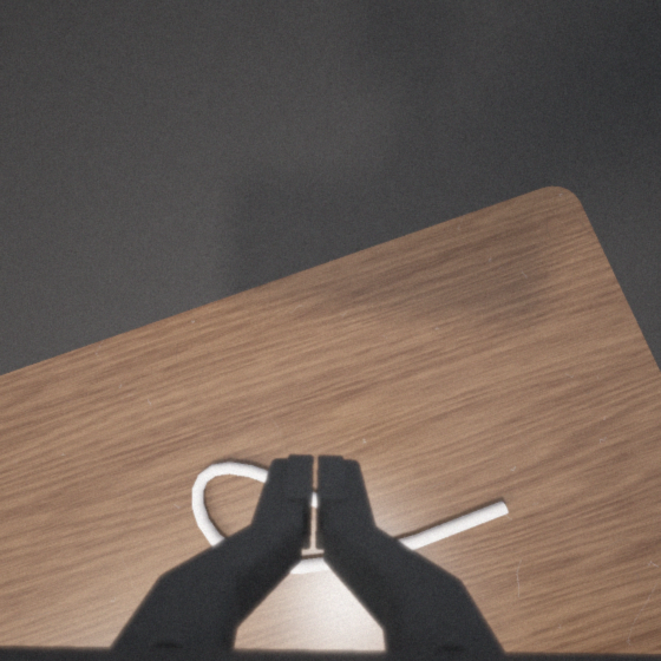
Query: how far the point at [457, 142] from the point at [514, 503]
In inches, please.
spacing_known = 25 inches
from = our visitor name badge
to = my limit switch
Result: 9 inches
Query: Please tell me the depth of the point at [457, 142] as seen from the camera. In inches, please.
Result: 11.2 inches
